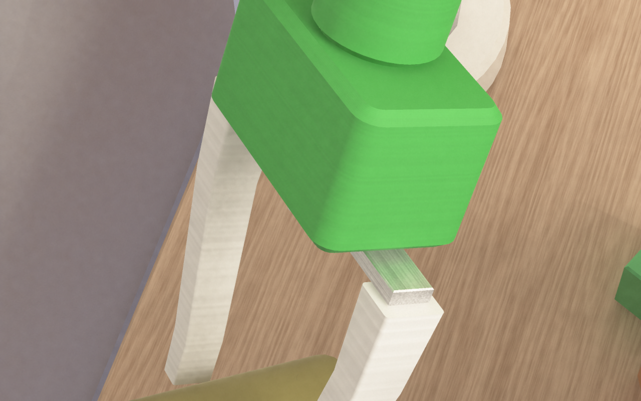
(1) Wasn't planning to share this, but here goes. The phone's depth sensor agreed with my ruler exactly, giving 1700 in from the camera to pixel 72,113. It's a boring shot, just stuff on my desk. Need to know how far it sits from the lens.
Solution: That 1700 in doesn't fit this picture. I'd estimate 52.6 in.
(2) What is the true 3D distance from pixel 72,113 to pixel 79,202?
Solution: 4.1 in.
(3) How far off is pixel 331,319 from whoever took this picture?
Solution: 39.7 in.
